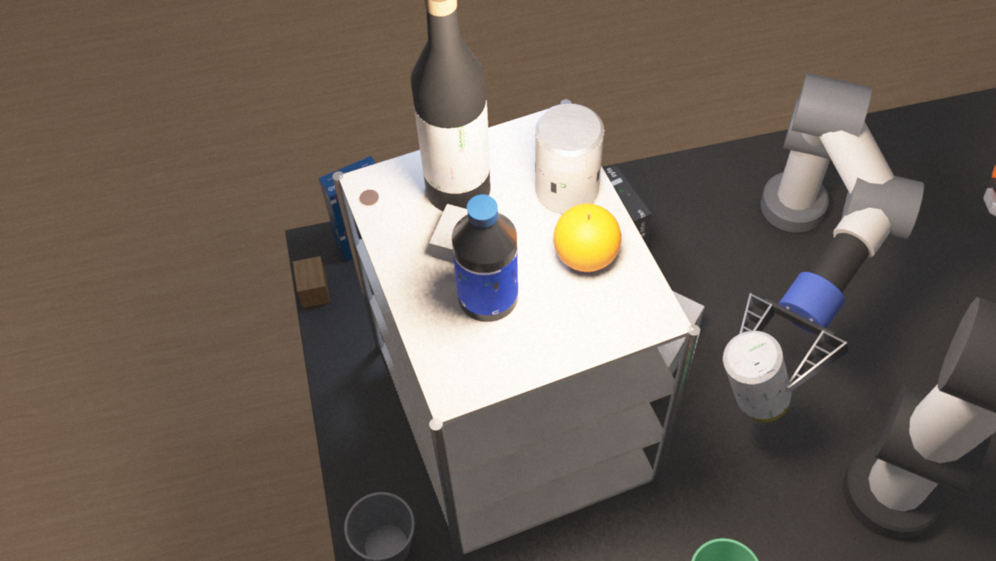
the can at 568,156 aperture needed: 2.8 inches
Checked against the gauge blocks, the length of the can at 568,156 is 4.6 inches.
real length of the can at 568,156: 4.6 inches
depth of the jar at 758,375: 51.3 inches
